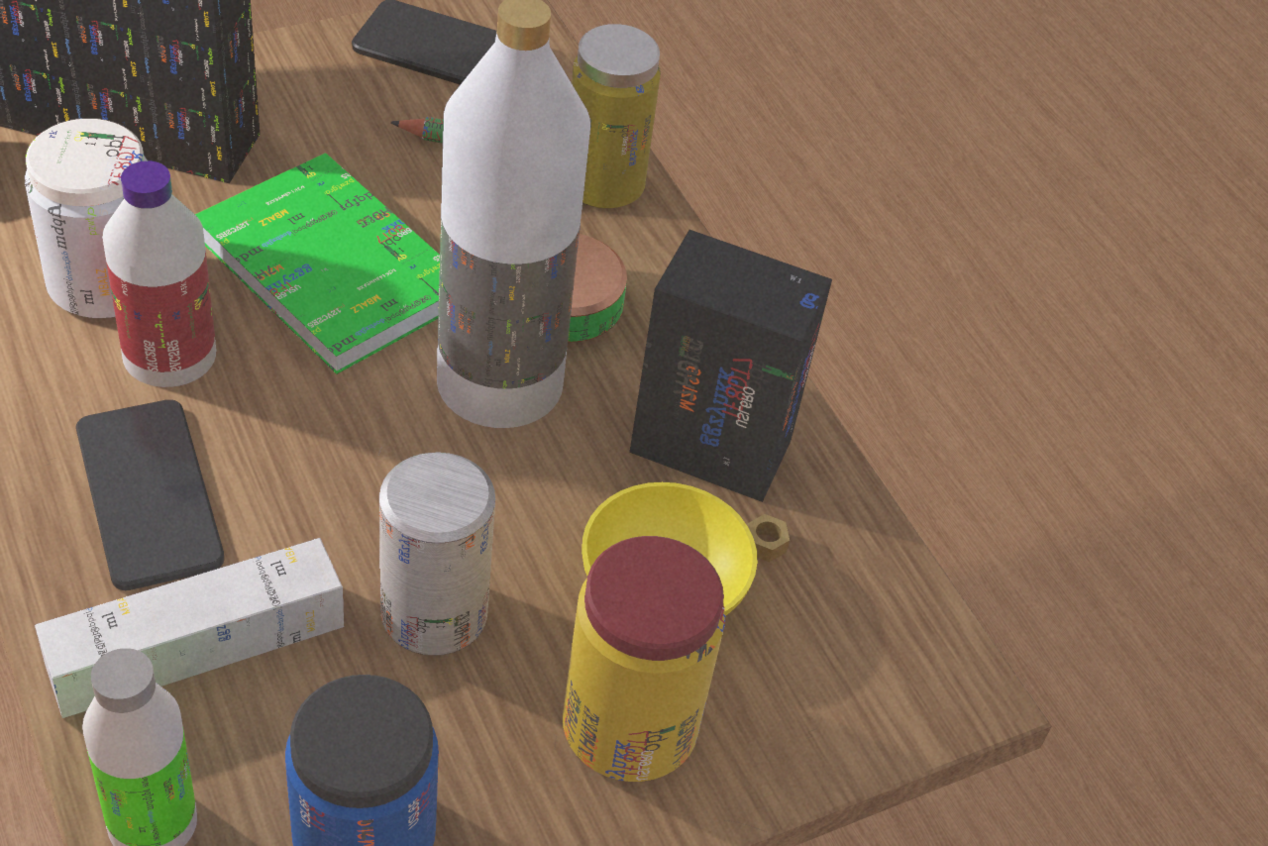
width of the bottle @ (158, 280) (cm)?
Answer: 6.1 centimeters
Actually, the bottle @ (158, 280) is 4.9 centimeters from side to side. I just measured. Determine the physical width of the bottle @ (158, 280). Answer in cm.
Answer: 4.9 centimeters
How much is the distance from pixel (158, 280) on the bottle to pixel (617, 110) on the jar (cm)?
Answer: 28.7 centimeters
